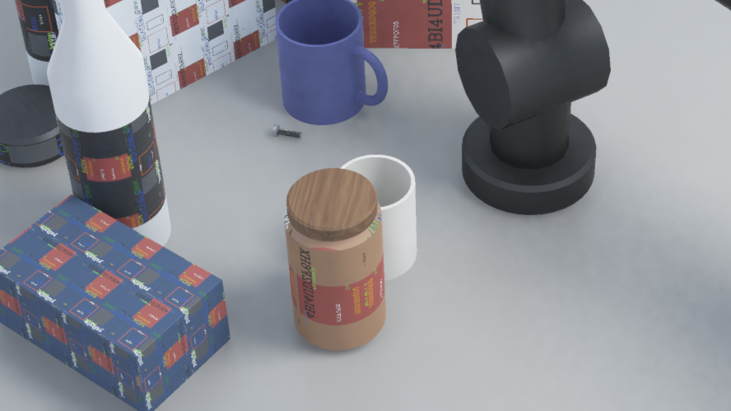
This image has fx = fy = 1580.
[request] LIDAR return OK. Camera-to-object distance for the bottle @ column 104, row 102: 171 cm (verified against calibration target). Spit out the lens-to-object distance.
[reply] 171 cm
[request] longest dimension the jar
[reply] 20.9 cm
